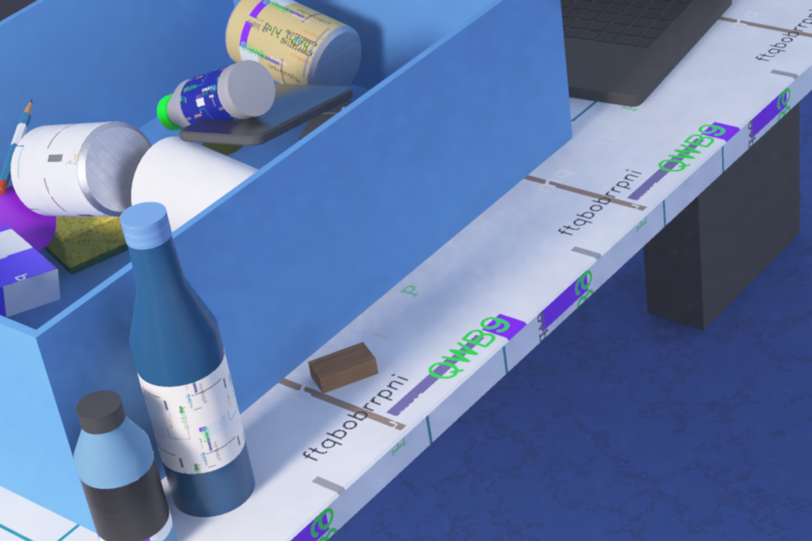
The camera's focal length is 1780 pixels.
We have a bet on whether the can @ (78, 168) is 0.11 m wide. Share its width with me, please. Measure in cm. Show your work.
Depth ~ 138.6 cm
Endpoints: (80, 216), (82, 124)
Size in pixels = sqrt((82 - 80)**2 + (216 - 124)**2) = 92 px
Real size = depth * size in pixels / focal length = 138.6 * 92 / 1780 = 7.2 cm
